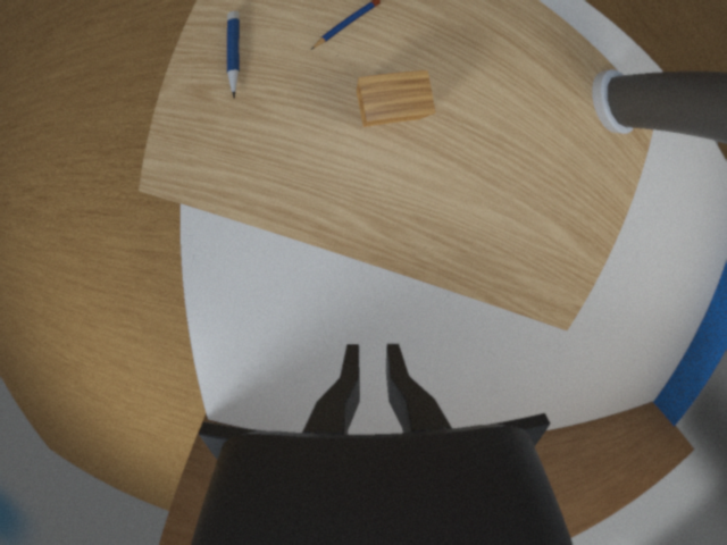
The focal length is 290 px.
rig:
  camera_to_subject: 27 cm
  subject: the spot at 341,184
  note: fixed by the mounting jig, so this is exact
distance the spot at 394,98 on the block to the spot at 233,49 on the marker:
16.4 cm
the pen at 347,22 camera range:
19.9 cm
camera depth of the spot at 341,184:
27 cm
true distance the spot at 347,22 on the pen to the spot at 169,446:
251.4 cm
